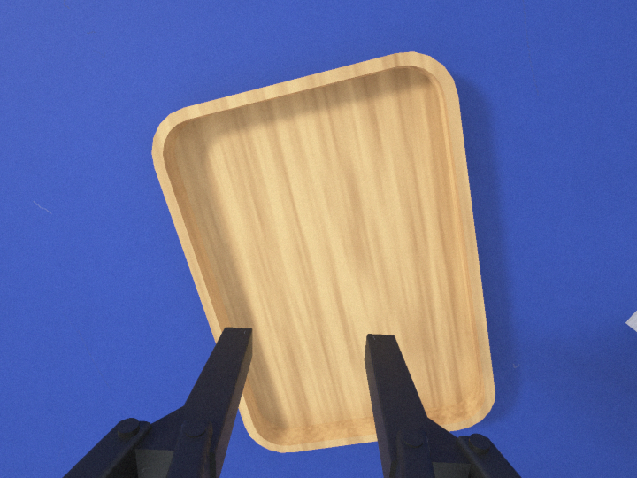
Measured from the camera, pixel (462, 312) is 24.5 centimetres away.
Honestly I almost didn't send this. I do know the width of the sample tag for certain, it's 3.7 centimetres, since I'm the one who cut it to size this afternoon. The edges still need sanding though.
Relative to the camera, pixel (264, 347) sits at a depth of 26.1 centimetres.
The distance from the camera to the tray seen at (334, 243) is 23.7 centimetres.
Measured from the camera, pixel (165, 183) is 21.6 centimetres away.
